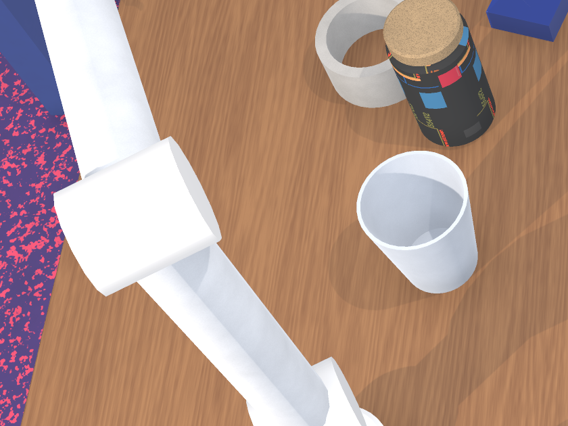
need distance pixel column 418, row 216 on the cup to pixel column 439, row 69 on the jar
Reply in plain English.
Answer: ~12.5 cm
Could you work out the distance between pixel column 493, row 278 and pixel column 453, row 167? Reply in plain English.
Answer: Looks like 11.1 cm.
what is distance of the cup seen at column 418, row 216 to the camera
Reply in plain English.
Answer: Roughly 127.6 cm.
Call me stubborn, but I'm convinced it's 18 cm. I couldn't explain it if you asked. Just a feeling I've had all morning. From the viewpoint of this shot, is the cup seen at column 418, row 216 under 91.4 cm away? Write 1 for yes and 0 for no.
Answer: 0
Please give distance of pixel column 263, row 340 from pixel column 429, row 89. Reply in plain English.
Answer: Approximately 36.2 cm.
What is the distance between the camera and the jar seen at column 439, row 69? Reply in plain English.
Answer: It's 123.2 cm away.
